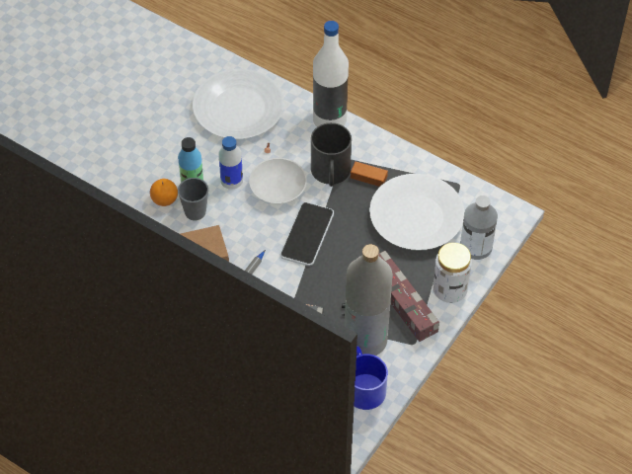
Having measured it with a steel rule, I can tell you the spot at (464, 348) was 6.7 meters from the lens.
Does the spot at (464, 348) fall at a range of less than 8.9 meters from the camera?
yes
